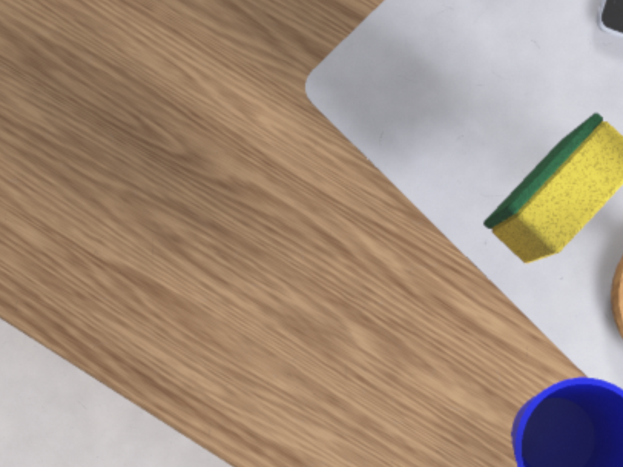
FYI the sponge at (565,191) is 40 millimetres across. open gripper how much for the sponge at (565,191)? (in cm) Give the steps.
Real size ≈ 4.0 cm (your figure)
Answer: 4.0 cm
